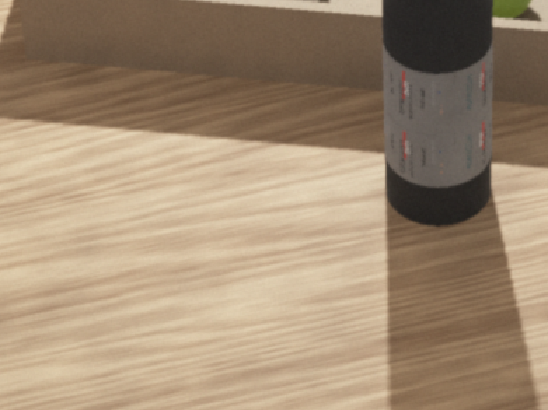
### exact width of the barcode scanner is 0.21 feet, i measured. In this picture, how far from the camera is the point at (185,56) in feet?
8.3 feet.

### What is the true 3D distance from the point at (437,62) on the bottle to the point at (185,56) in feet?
0.9 feet.

